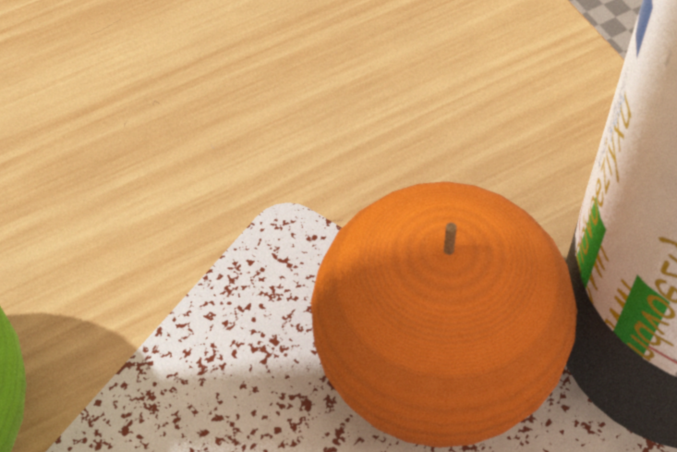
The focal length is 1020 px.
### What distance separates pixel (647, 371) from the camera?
~24.8 centimetres

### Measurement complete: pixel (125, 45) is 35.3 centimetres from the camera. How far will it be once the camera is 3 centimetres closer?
32.3 centimetres

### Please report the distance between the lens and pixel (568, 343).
~24.3 centimetres

